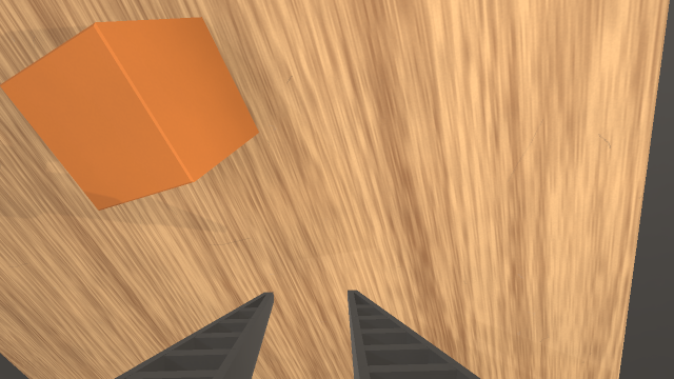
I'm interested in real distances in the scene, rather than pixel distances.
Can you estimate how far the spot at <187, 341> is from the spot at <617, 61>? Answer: 15.8 centimetres.
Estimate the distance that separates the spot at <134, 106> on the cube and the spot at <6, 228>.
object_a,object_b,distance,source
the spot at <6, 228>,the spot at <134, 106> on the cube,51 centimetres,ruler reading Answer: 51 centimetres.
